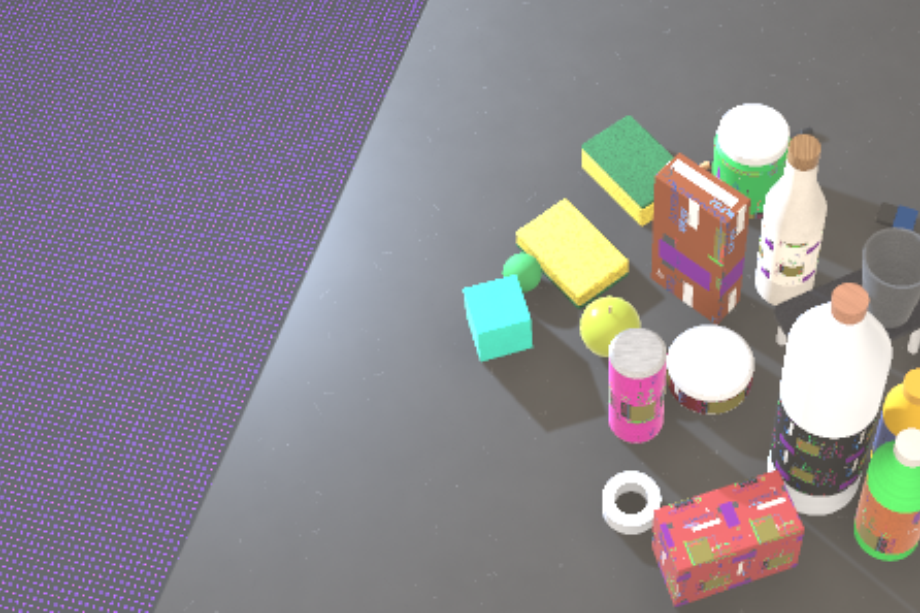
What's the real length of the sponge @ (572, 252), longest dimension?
Around 0.11 meters
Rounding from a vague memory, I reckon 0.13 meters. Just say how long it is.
Around 0.11 meters
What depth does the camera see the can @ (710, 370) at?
Around 1.6 meters
